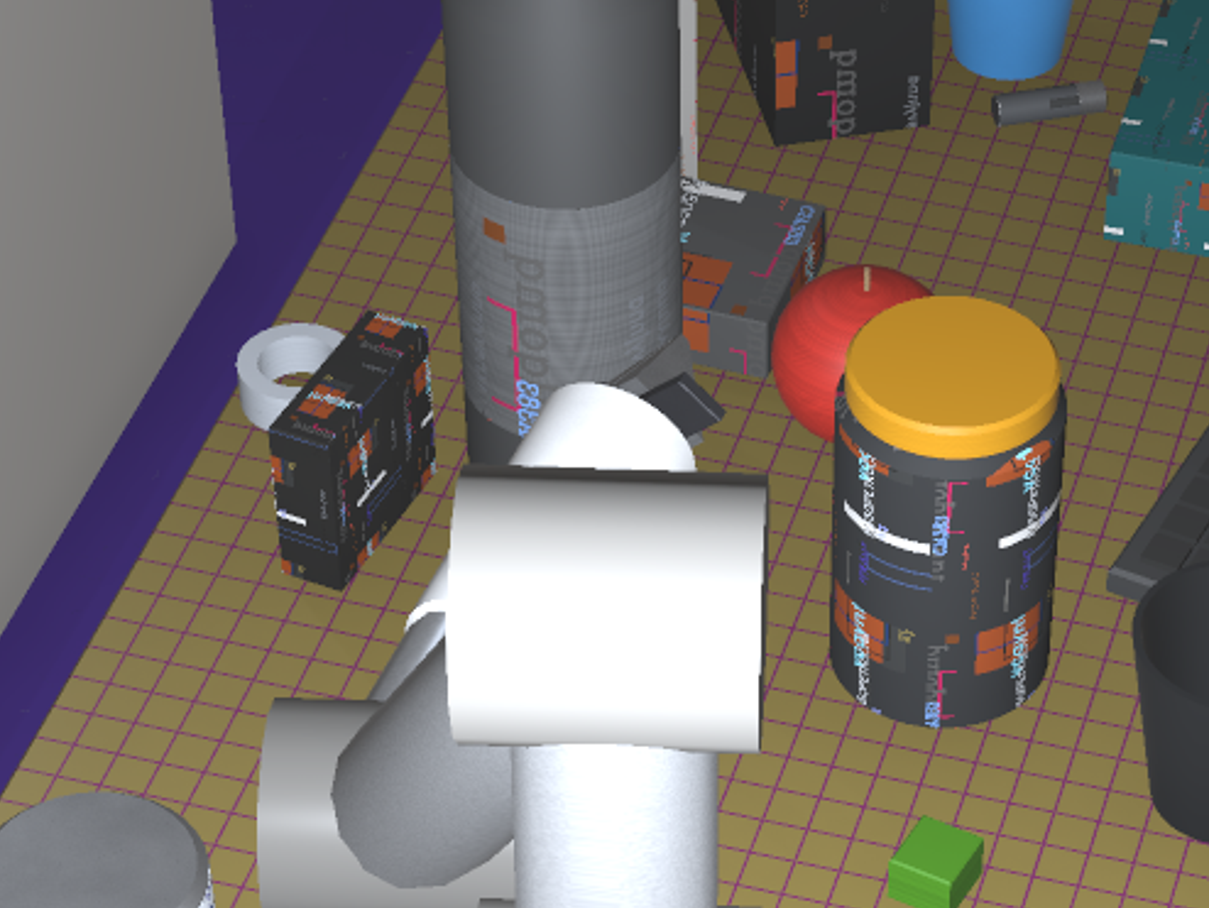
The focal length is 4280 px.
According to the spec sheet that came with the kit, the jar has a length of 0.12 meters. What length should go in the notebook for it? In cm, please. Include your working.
Real size = 12.0 cm (given)
So the length is 12.0 cm.
